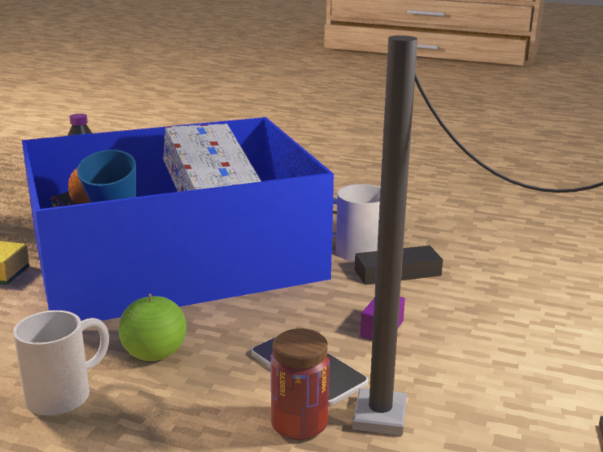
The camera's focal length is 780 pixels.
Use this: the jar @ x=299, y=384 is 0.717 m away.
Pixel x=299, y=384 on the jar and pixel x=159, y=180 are 0.556 m apart.
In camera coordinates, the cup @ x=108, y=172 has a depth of 0.999 m.
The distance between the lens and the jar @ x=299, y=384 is 0.717 m.
